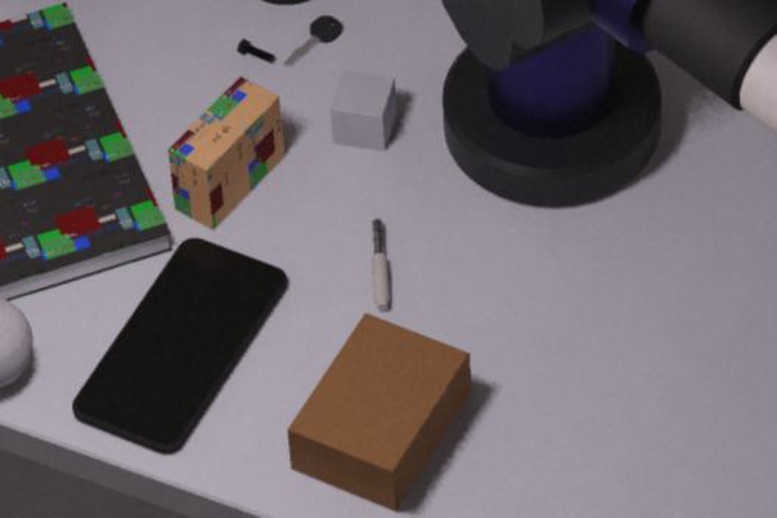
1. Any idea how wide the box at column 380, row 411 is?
0.08 metres.
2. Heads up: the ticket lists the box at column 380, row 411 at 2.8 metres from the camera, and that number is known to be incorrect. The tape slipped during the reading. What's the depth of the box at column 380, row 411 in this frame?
2.63 metres.
